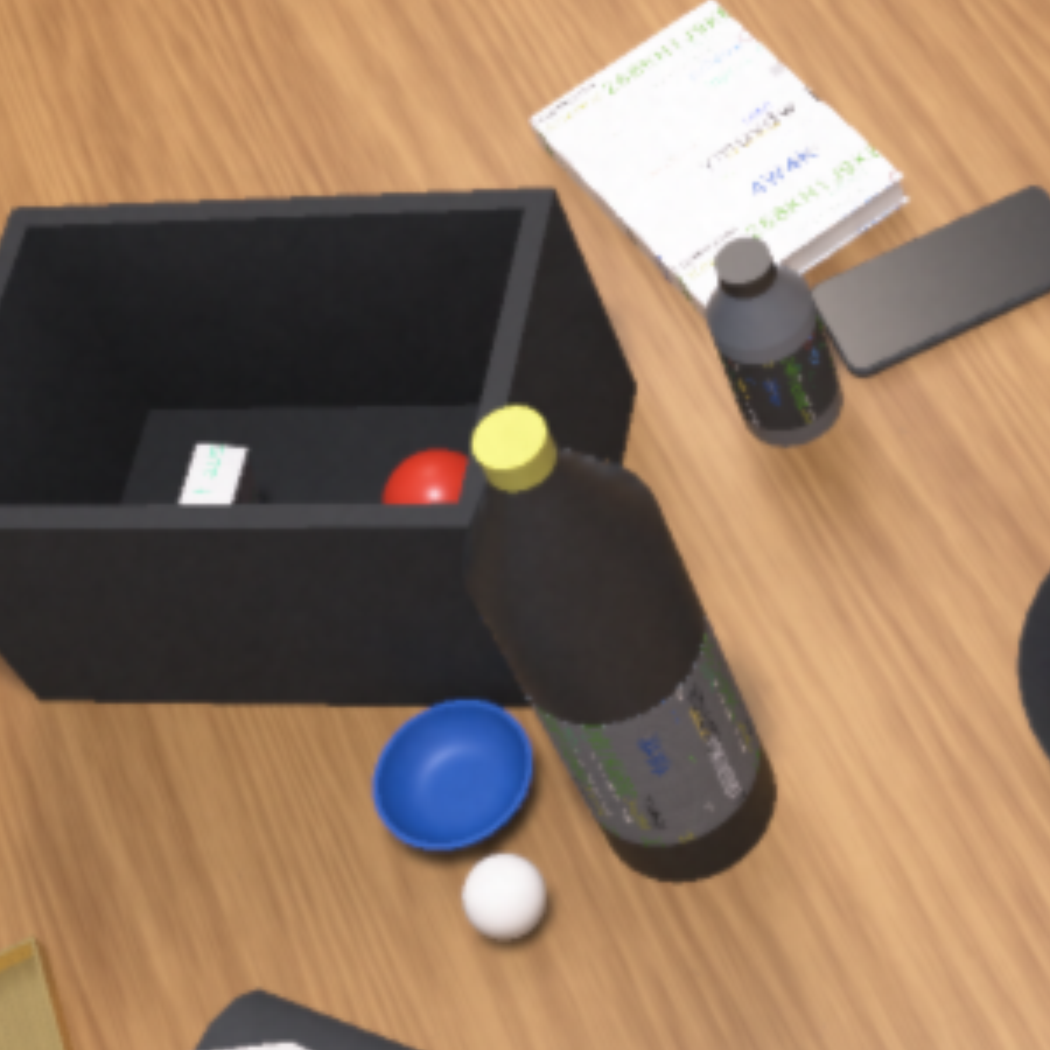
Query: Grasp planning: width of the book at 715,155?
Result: About 14 centimetres
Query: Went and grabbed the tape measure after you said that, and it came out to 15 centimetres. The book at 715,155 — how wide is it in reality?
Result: 15 centimetres
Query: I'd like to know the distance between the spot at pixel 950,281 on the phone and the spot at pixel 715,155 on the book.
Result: About 18 centimetres
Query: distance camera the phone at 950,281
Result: About 161 centimetres
